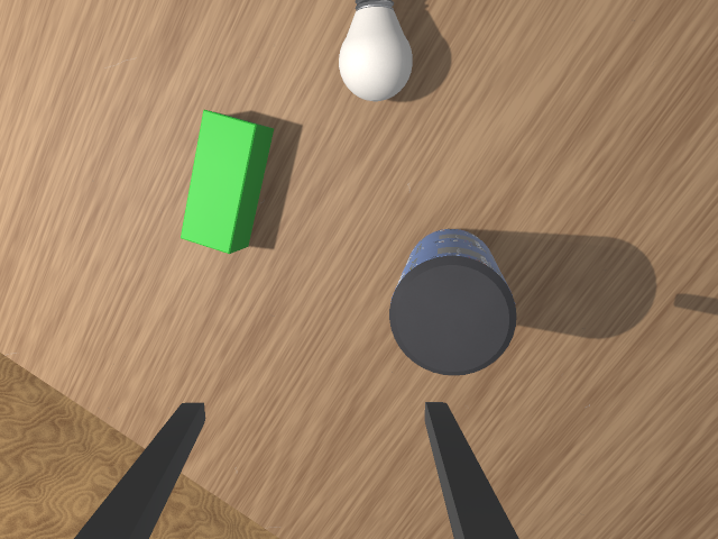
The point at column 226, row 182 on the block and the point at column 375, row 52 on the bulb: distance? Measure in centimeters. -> About 13.7 cm, straight-line.
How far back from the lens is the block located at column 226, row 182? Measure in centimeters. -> Maybe 34.4 cm.
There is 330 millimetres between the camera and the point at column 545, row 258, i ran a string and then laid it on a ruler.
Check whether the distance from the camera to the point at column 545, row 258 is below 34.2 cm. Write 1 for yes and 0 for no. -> 1
